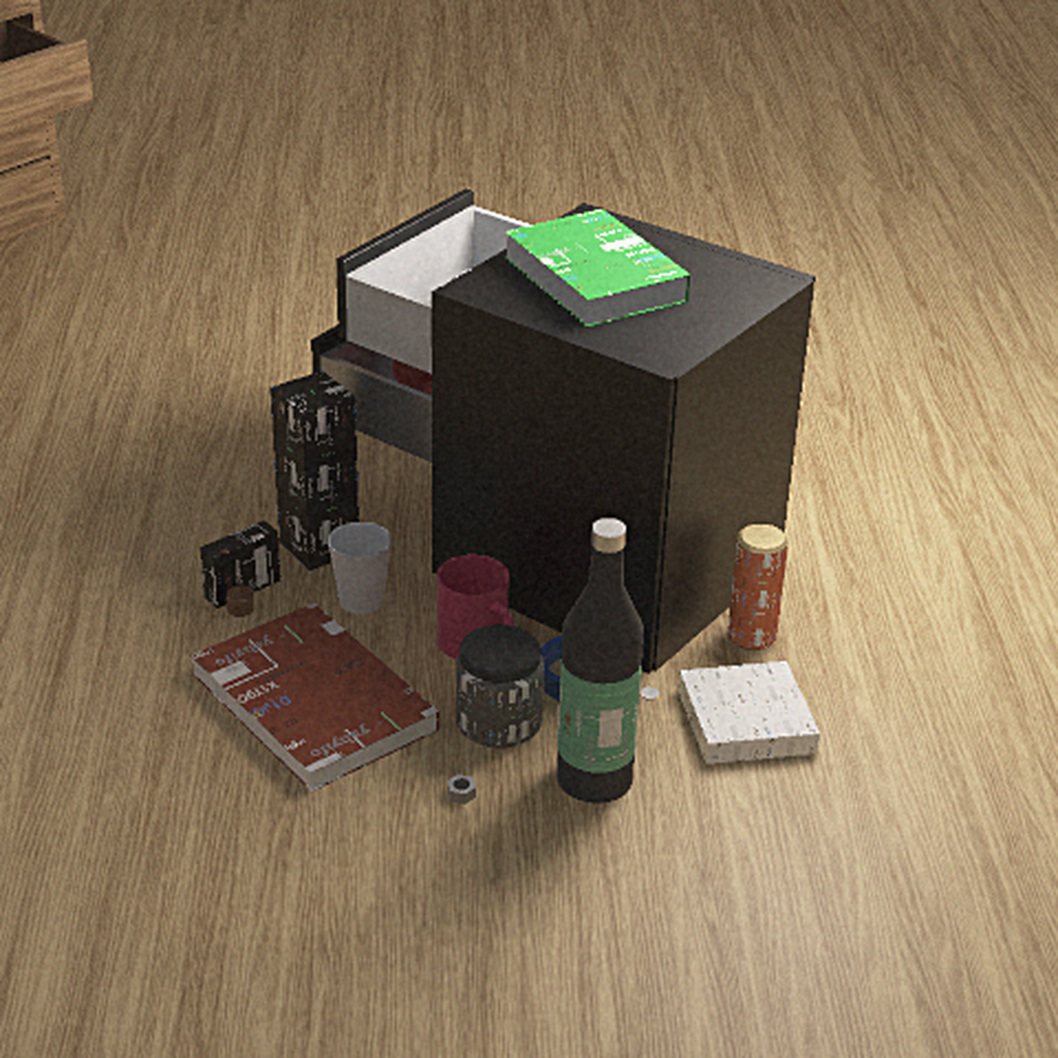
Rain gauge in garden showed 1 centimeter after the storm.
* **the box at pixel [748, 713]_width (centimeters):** 12
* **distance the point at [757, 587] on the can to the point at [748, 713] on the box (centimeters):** 15
